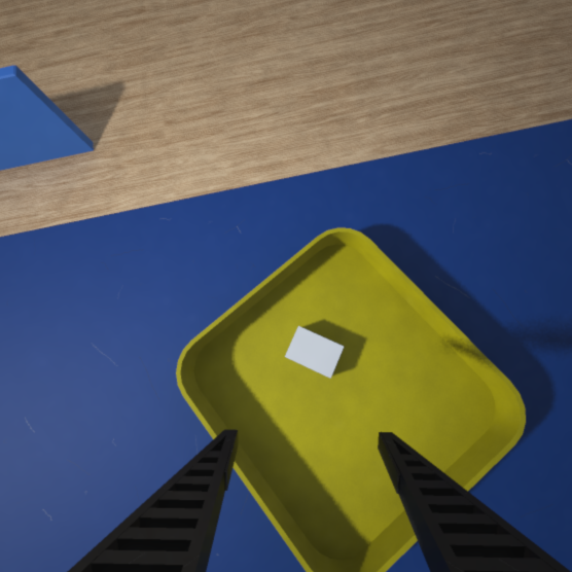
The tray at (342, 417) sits 25 centimetres from the camera.
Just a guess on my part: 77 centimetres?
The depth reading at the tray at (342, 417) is 25 centimetres.
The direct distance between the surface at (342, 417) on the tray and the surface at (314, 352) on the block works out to 6 centimetres.
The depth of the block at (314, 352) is 25 centimetres.
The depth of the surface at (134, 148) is 126 centimetres.
